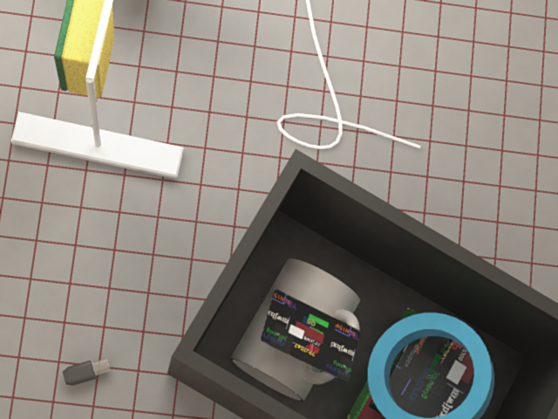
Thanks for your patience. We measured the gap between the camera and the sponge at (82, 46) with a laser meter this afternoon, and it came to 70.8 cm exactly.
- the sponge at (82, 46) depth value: 70.8 cm.
